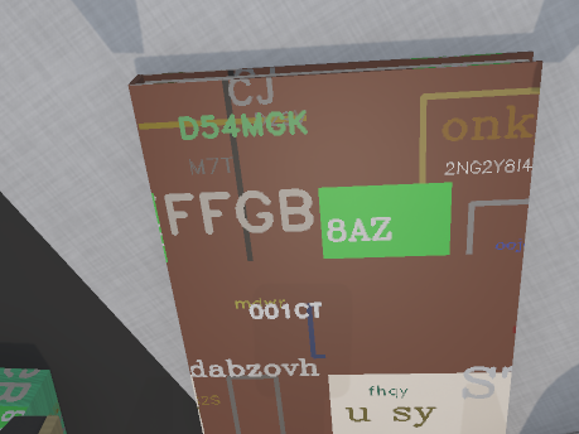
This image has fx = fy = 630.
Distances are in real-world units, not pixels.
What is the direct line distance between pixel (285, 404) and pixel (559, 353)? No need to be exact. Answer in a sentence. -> The distance is about 11 cm.
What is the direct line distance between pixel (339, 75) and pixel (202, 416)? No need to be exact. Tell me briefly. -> Roughly 15 cm.
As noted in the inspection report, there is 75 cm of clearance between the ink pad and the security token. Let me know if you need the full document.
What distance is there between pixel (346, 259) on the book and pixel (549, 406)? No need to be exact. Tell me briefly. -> Estimated: 11 cm.
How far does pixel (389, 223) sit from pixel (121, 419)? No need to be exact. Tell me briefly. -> About 16 cm apart.
